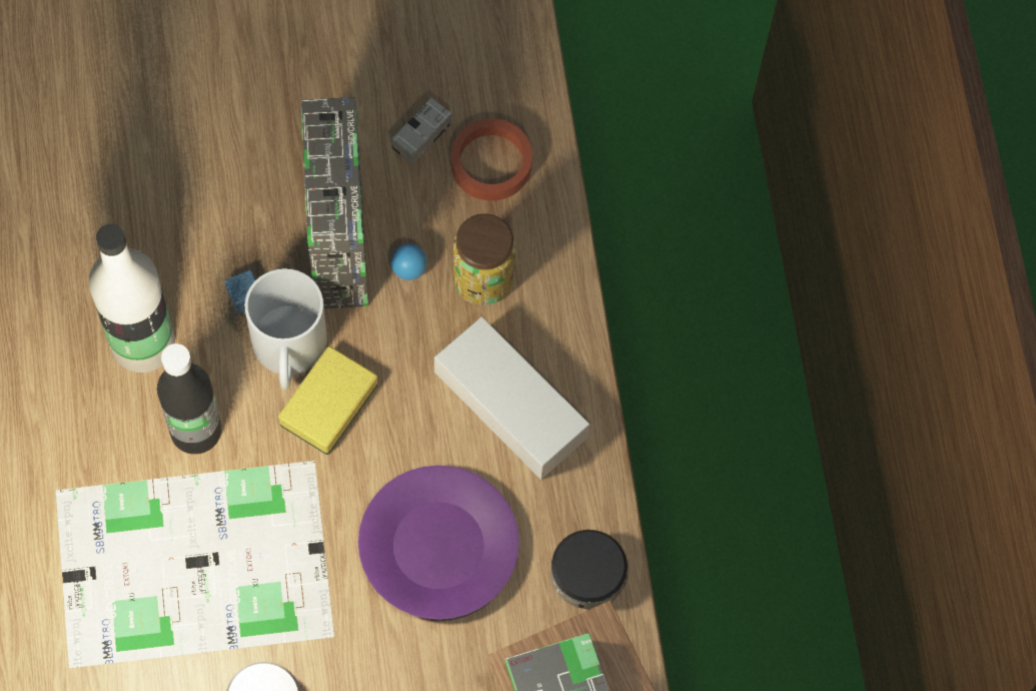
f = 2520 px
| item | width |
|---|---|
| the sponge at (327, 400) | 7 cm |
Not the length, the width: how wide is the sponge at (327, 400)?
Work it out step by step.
Physical span = 7.0 cm (from the question)
Answer: 7.0 cm
